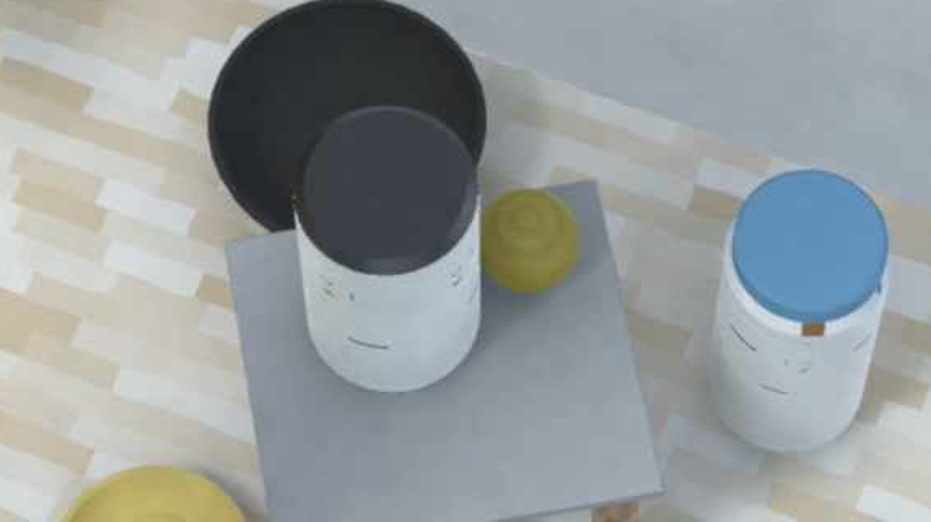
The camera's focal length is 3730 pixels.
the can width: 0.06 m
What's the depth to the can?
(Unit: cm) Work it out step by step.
Real size ≈ 6.0 cm (your figure)
Opposite edges: (300, 252), (479, 246)
Size in the image = sqrt((479 - 300)^2 + (252 - 246)^2) = 179 px
Distance from the camera = focal length * real size / size in the image = 3730 * 6.0 / 179 = 125.0 cm
